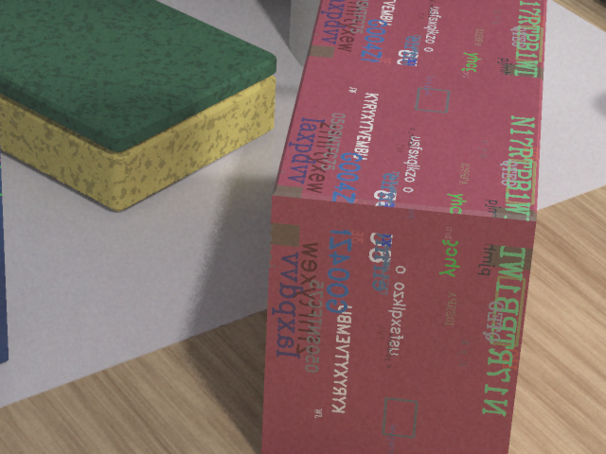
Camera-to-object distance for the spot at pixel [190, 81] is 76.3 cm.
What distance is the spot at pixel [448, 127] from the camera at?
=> 62 cm
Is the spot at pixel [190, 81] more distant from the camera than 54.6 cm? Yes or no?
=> Yes
